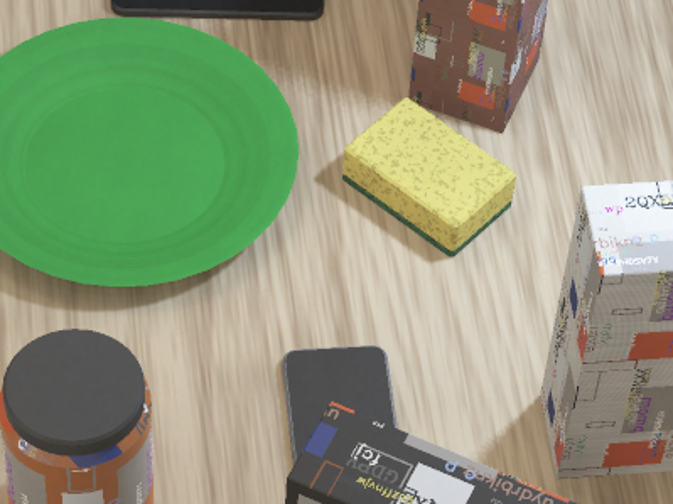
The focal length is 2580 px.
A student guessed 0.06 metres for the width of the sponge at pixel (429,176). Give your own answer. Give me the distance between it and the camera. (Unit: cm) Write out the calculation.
Physical size ≈ 7.1 cm
Edge pixels: (398, 218), (459, 133)
Apparent size = sqrt((459 - 398)^2 + (218 - 133)^2) = 105 px
Depth = focal length * physical size / apparent size = 2580 * 7.1 / 105 = 174.5 cm
